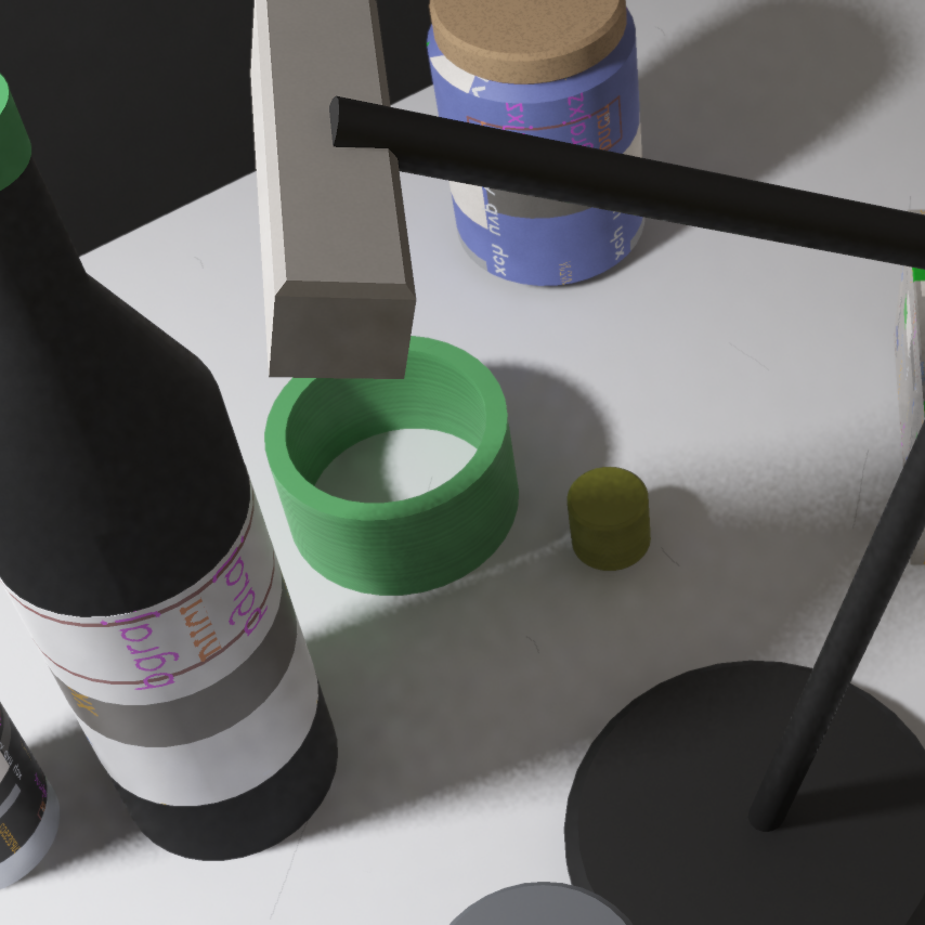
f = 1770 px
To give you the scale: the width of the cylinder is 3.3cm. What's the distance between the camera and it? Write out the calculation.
True span ~ 3.3 cm (as stated)
Edge pixels: (569, 521), (649, 516)
Span in pixels = sqrt((649 - 569)**2 + (521 - 516)**2) = 80 px
Distance = focal length * true span / span in pixels = 1770 * 3.3 / 80 = 73.0 cm
